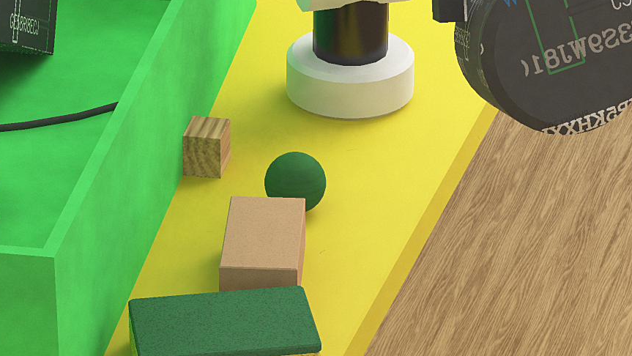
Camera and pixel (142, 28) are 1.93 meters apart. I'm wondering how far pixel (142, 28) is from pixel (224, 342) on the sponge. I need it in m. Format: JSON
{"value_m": 0.52}
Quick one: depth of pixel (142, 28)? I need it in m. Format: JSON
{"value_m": 1.93}
